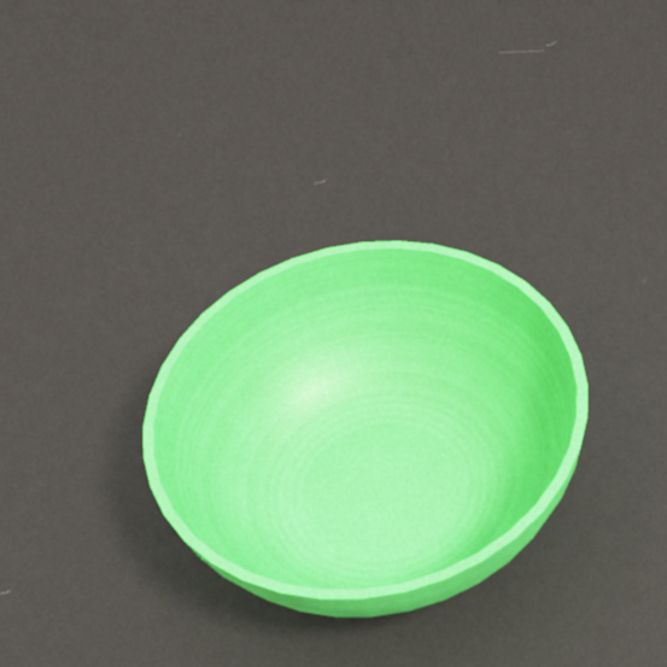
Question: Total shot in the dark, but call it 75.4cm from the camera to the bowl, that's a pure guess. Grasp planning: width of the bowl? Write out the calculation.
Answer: Depth ≈ 47.8 cm
Edges: (144, 428), (583, 428)
Size in the image = 583 - 144 = 439 px
Focal length ≈ 1630 px
Actual size = depth × size in the image / focal length = 47.8 × 439 / 1630 = 12.9 cm
